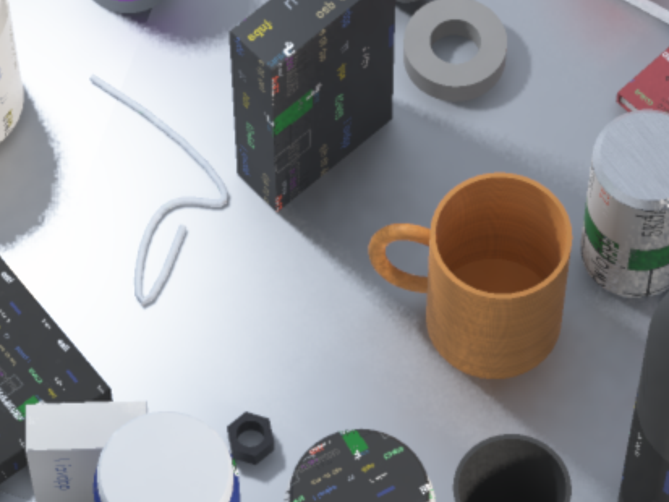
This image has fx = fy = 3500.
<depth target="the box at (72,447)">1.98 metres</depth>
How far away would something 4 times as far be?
7.92 metres
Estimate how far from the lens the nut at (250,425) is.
2.07 metres
